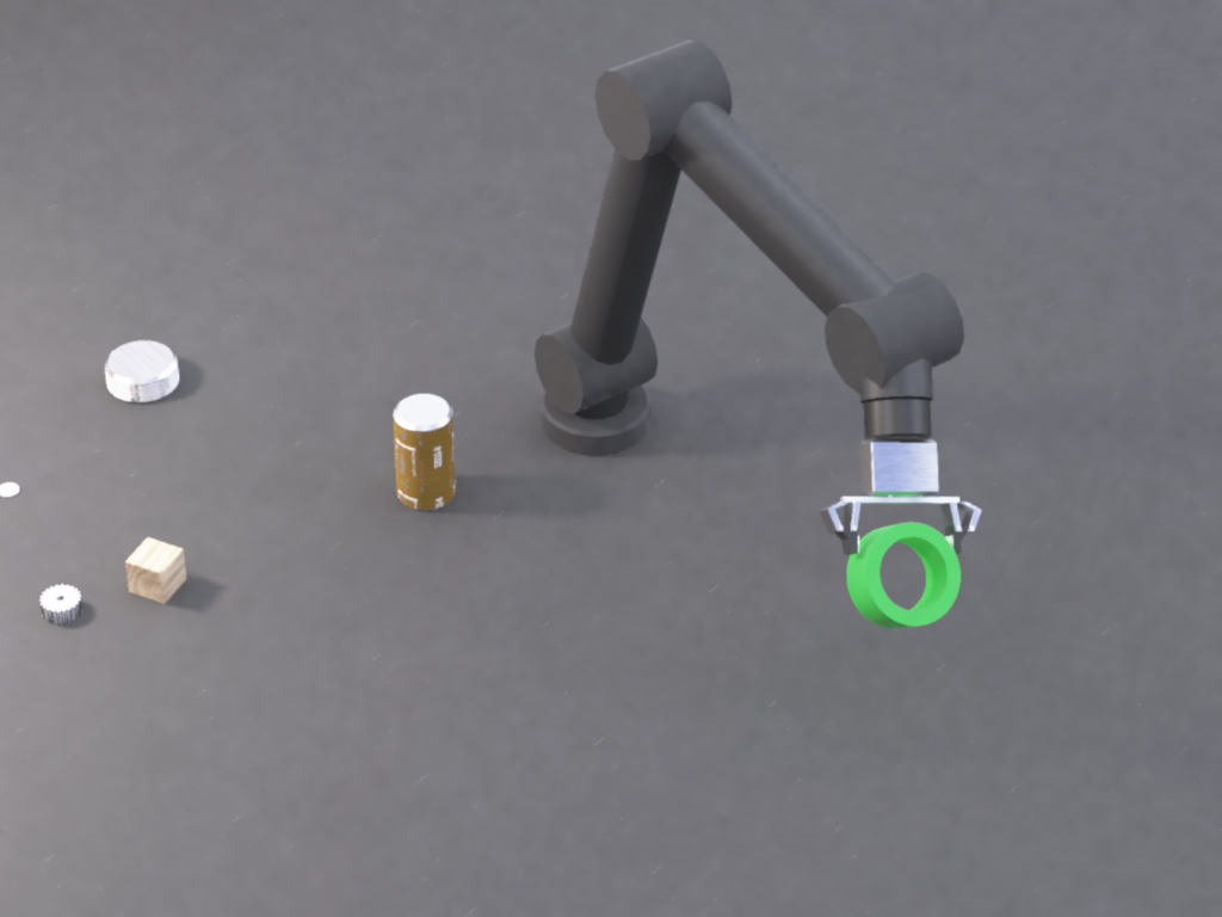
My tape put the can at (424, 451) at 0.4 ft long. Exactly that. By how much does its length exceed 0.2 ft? 0.2 ft.
